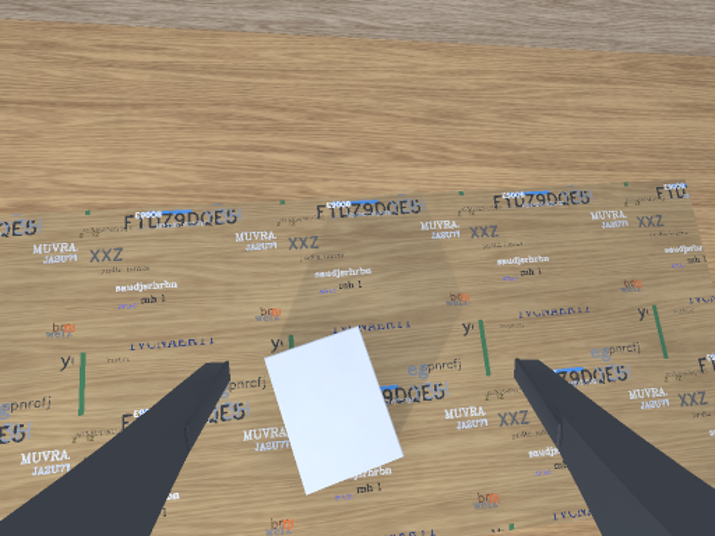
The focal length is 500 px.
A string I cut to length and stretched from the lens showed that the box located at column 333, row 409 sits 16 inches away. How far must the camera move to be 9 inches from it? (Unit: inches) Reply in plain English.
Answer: Going by the figure you gave, it's 7 inches.
